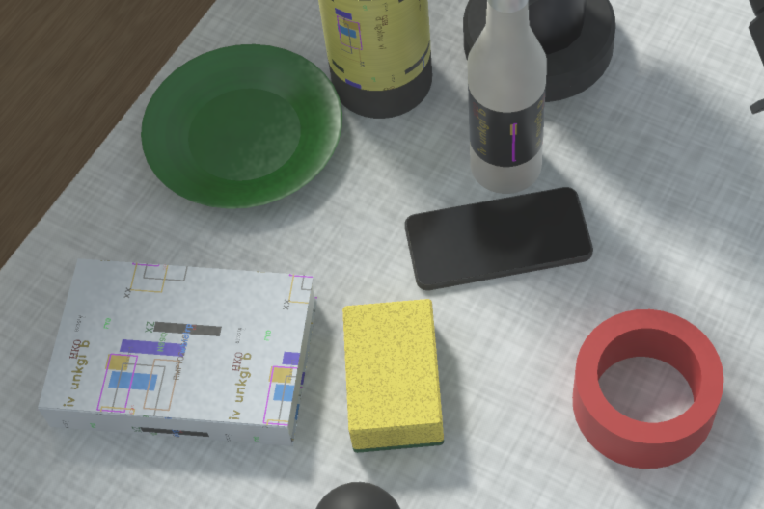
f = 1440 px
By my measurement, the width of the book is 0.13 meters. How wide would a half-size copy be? 0.065 meters
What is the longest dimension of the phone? 0.14 meters
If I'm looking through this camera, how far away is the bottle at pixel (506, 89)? 1.046 meters
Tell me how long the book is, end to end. 0.184 meters
